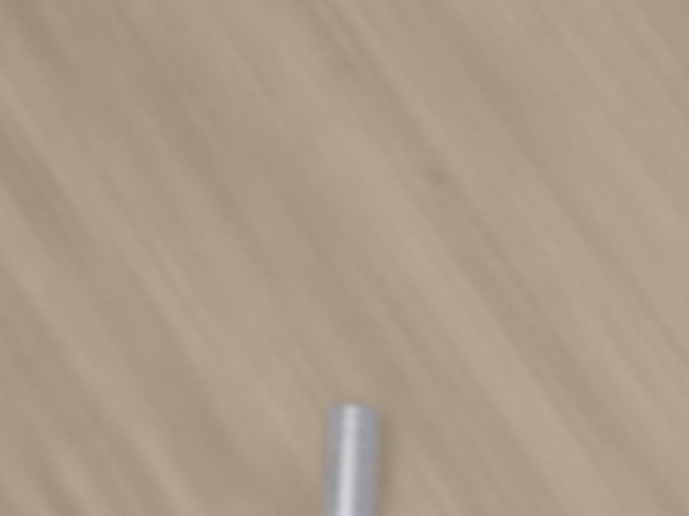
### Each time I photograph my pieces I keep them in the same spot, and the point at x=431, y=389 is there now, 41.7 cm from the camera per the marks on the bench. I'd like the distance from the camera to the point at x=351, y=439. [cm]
40.3 cm from the camera.

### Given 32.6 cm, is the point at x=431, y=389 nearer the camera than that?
no

